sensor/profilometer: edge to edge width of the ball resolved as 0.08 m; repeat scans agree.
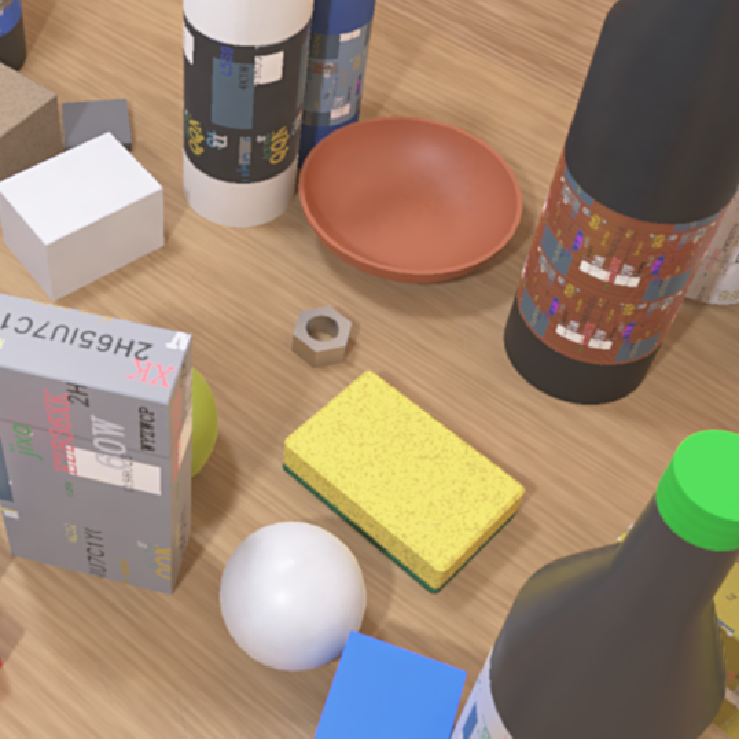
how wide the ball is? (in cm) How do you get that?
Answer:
True size ≈ 8.0 cm (given)
So the width is 8.0 cm.
